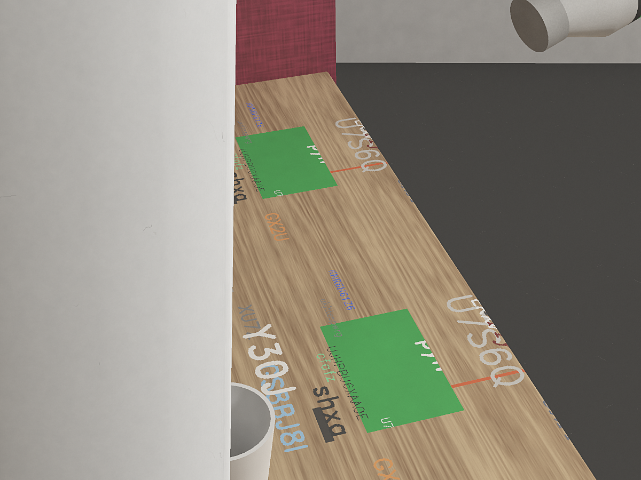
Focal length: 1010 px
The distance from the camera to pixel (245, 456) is 64.9 centimeters.
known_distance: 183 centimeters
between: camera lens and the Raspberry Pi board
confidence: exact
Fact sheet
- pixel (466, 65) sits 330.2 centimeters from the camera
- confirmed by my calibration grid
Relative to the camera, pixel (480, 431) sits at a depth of 77.5 centimeters.
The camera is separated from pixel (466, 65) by 330.2 centimeters.
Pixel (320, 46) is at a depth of 123.4 centimeters.
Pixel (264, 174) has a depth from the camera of 107 centimeters.
